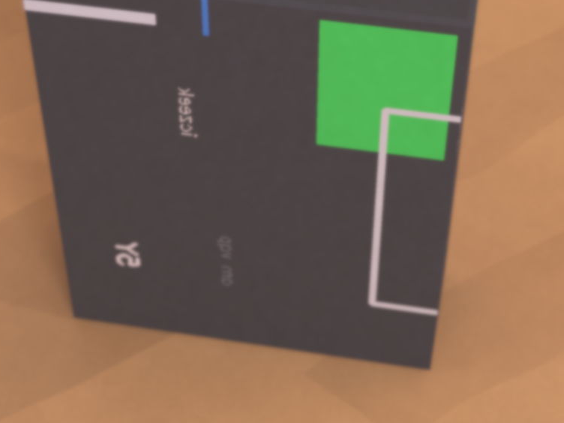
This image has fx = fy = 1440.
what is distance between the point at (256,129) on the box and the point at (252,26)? That's roughly 2.1 centimetres.
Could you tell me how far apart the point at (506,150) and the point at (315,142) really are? 8.8 centimetres or so.
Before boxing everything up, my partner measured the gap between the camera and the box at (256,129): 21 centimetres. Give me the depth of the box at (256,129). 21 centimetres, as you mentioned.
